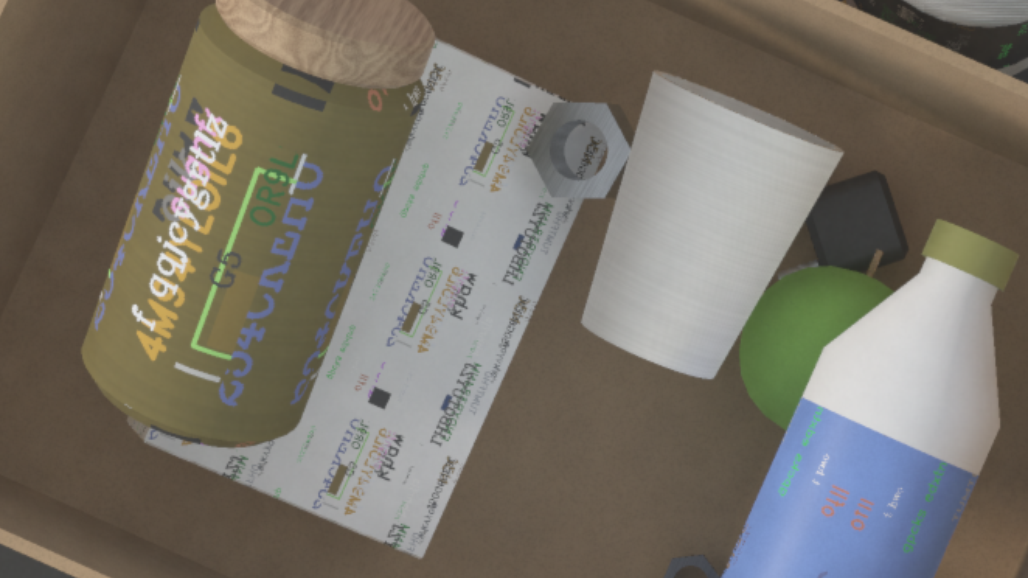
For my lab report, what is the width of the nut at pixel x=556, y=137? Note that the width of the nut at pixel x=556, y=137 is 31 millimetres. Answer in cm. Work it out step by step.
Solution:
Physical span: about 3.1 cm (from the question)
No estimate is needed, so the answer is 3.1 cm.
